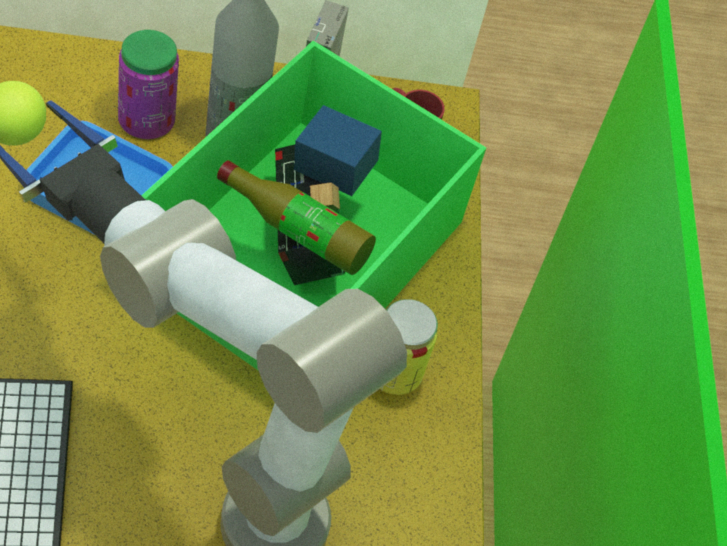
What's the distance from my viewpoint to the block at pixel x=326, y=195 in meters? 1.9
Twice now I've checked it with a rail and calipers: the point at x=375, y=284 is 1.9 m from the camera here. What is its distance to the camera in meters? 1.9
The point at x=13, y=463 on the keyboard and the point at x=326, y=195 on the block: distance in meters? 0.5
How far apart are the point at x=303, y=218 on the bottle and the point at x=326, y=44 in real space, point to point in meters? 0.3
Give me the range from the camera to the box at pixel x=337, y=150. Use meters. 2
